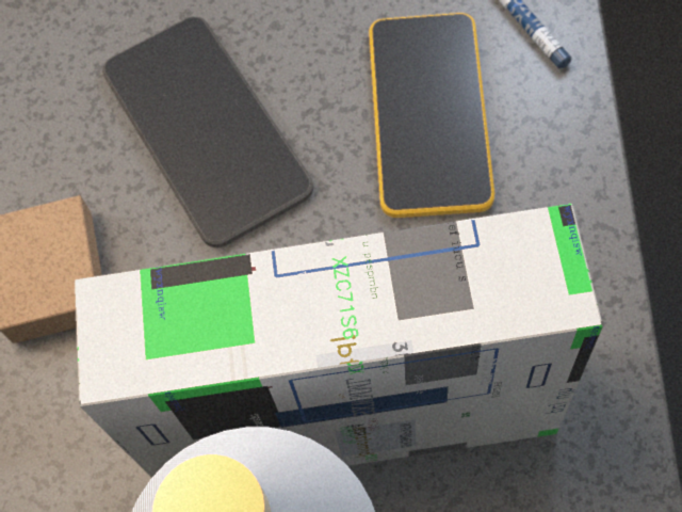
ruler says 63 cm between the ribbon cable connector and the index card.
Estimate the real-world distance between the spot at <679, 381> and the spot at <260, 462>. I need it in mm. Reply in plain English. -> They're about 1354 mm apart.
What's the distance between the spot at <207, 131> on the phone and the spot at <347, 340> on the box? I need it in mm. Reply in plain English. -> About 277 mm apart.
